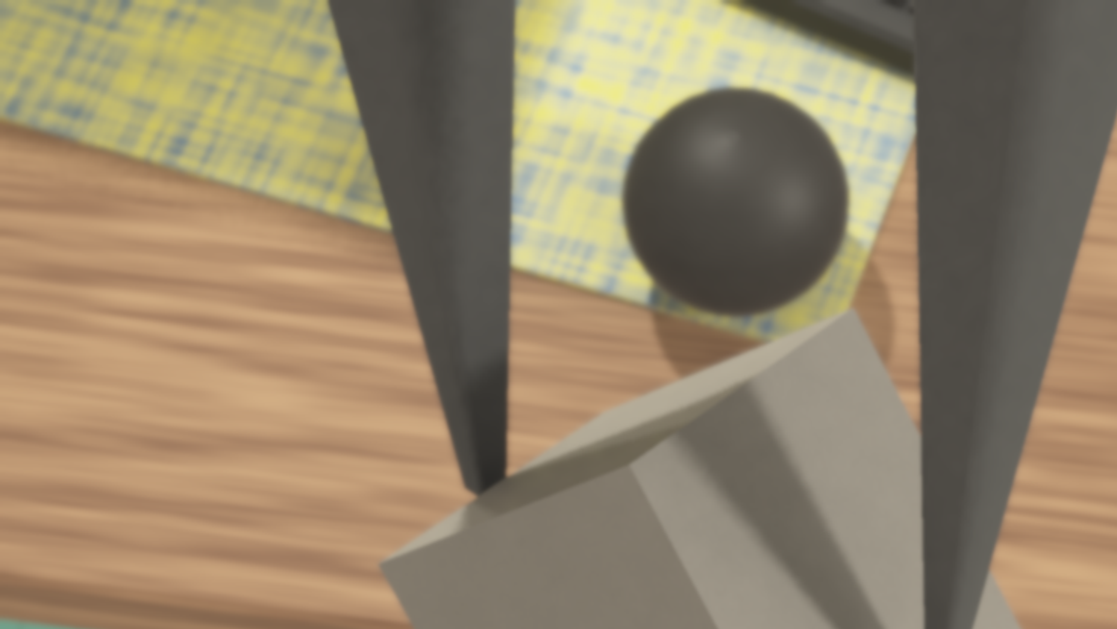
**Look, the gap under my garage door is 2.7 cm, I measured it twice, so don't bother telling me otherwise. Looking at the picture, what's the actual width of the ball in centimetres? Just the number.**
5.5

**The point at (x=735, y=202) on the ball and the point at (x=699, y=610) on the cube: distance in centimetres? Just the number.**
33.6

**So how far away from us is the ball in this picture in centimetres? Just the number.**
65.7

